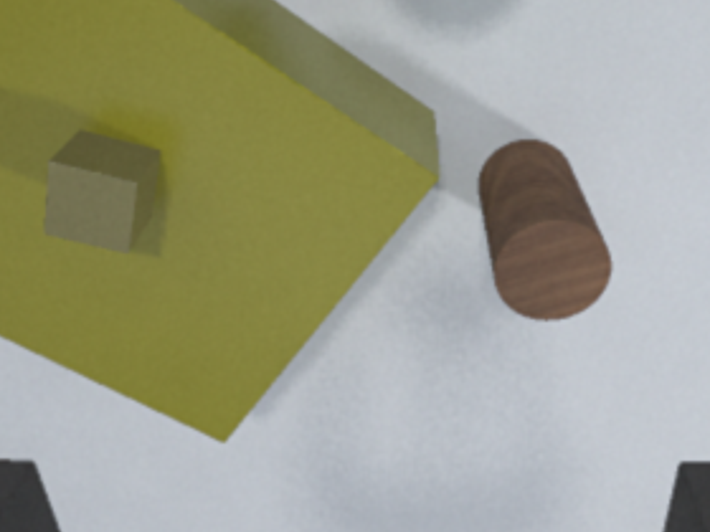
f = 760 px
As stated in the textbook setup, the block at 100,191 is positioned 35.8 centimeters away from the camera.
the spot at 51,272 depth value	43 centimeters
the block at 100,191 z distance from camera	35.8 centimeters
